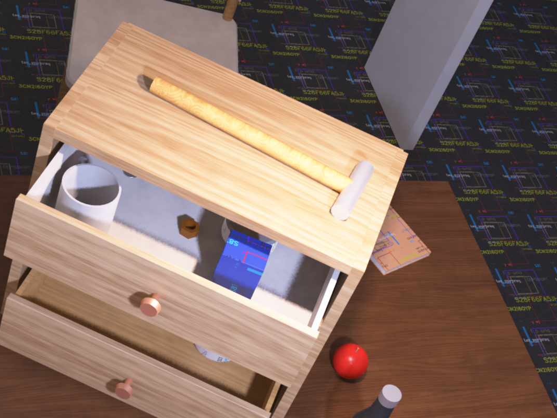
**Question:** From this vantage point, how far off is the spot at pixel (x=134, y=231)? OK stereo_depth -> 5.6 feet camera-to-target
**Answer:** 5.6 feet

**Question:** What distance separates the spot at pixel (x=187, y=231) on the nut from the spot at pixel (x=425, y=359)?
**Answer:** 2 feet

